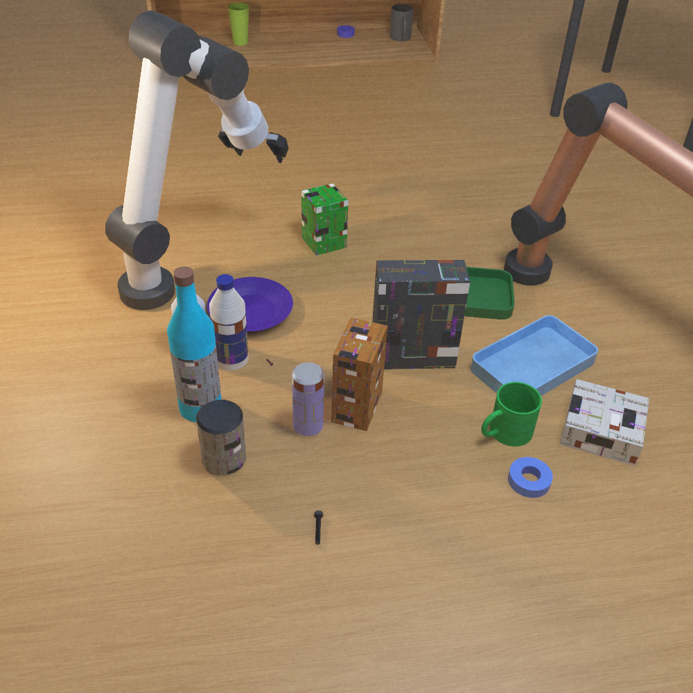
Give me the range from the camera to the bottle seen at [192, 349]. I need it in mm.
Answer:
1324mm.
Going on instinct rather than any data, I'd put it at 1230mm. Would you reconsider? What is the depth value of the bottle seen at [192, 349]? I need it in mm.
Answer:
1324mm.
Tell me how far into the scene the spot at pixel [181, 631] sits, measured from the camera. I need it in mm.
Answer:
1151mm.
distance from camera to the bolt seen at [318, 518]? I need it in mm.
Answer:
1288mm.
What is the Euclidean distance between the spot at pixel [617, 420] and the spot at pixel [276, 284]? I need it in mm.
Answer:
723mm.
